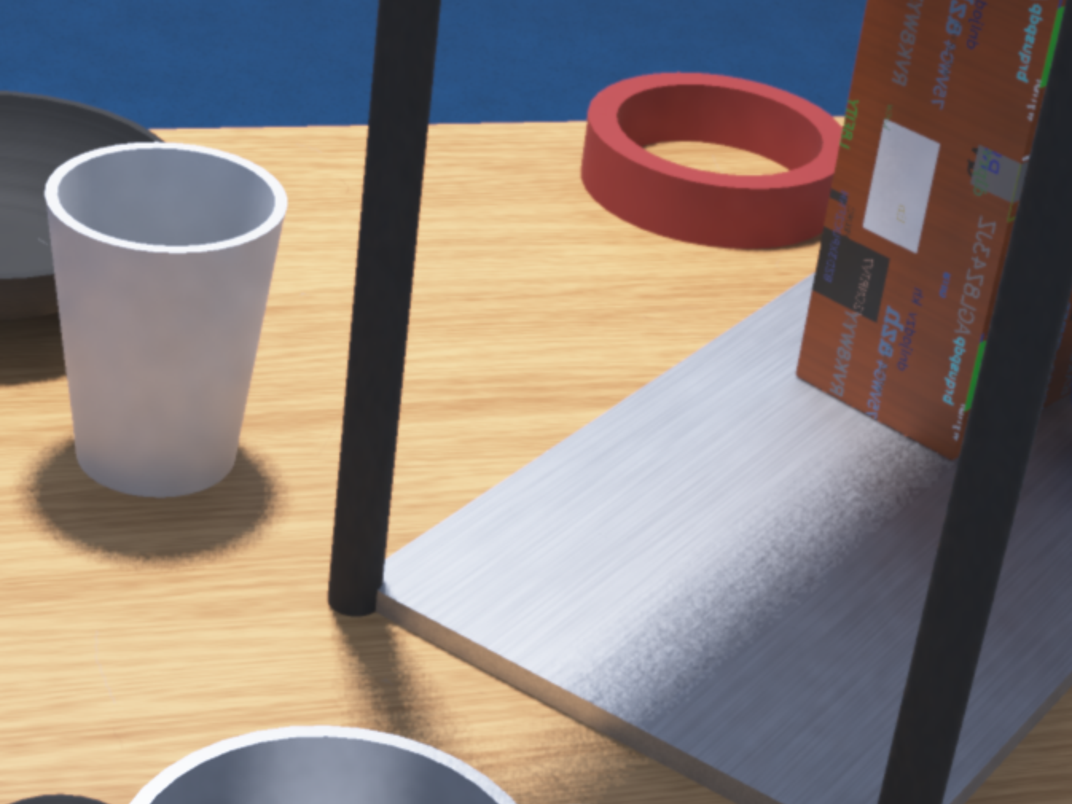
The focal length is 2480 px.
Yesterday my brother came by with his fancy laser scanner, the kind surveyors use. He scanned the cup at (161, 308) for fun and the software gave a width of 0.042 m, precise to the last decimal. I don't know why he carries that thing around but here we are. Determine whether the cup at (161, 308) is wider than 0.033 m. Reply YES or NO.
YES

